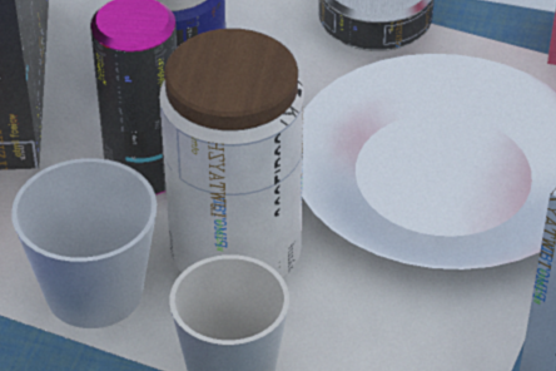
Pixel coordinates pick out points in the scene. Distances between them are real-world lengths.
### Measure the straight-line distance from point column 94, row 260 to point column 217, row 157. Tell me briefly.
Roughly 9.4 cm.

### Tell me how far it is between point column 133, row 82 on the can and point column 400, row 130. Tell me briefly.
It's about 21.2 cm.

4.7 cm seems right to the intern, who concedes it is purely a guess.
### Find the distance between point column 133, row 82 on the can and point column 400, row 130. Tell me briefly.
Straight line: 21.2 cm.

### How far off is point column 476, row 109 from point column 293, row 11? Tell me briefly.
Roughly 17.3 cm.

